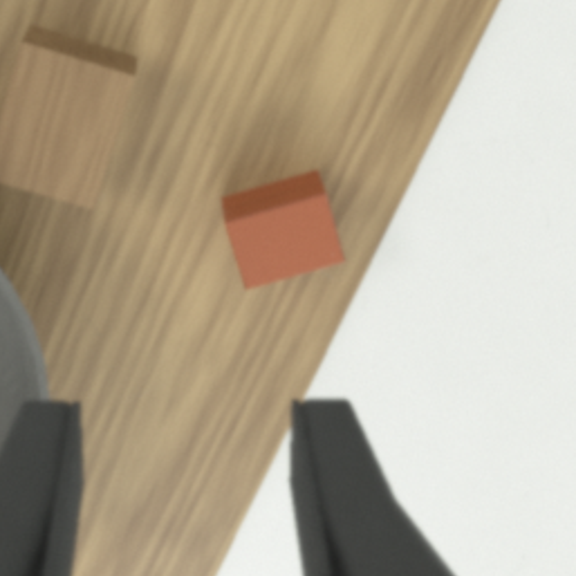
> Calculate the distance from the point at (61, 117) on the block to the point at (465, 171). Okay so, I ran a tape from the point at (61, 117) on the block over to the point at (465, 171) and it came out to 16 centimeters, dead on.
16 centimeters
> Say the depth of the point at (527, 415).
50.8 centimeters
